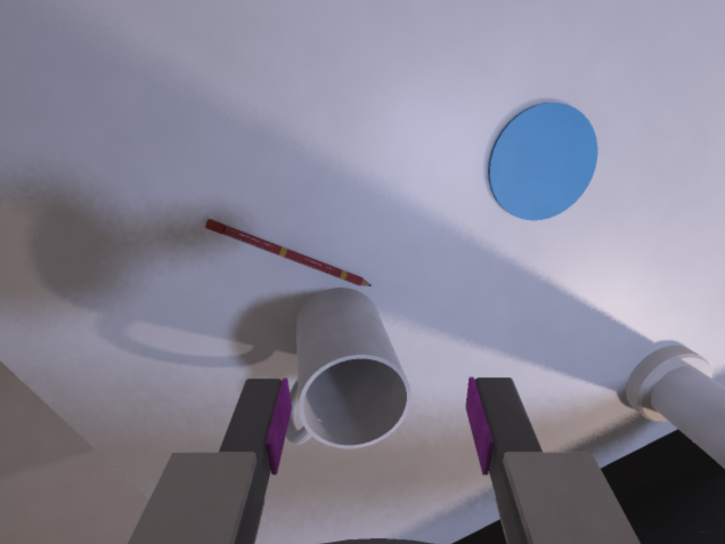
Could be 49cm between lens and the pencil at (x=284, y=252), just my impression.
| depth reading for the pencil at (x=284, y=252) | 35cm |
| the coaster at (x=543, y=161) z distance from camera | 36cm |
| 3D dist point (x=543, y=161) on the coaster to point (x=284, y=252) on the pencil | 23cm |
